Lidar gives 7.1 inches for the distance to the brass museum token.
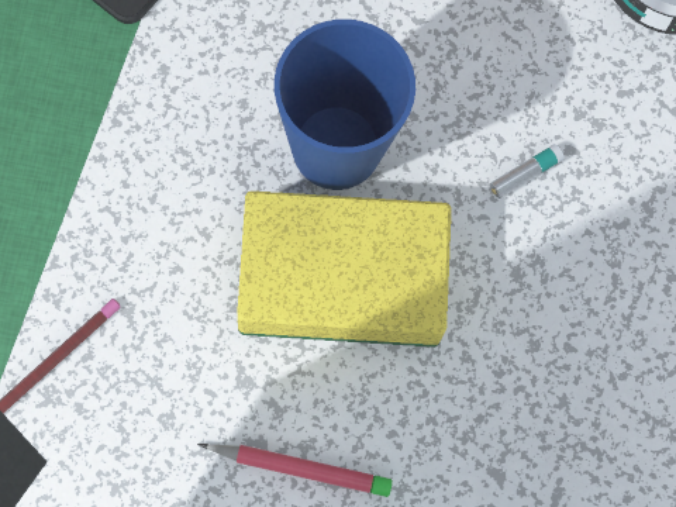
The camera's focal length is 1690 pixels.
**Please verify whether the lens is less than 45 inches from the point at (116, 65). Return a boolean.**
True

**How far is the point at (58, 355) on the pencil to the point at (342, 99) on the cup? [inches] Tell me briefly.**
They're about 8 inches apart.

